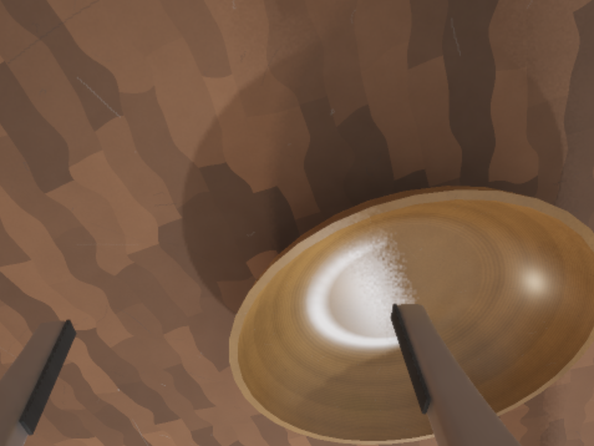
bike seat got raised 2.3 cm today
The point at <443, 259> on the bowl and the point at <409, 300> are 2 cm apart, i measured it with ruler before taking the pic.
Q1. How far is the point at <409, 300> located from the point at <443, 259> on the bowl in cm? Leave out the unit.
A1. 2

